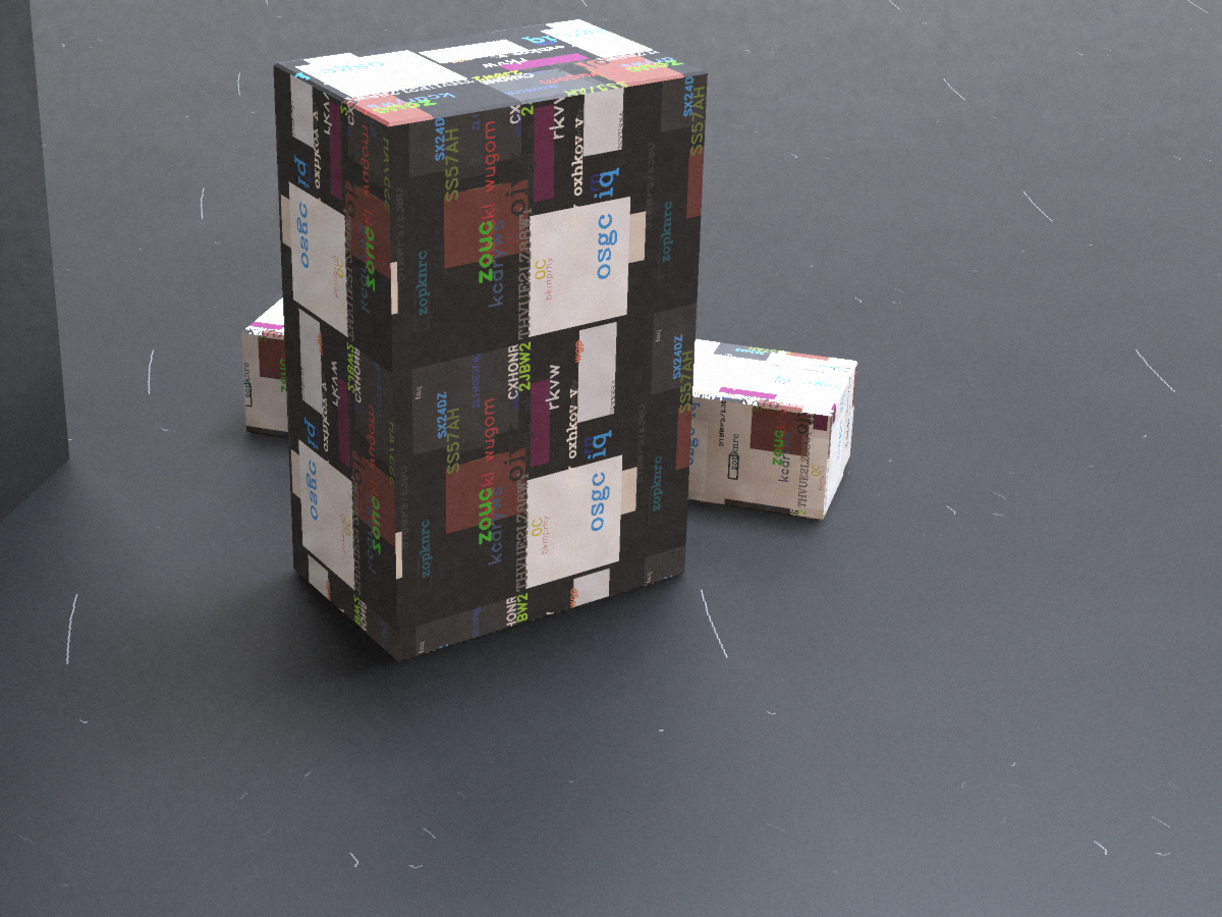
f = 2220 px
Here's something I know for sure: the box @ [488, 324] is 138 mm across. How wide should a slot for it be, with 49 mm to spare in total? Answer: 187 mm
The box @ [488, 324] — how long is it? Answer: Roughly 200 mm
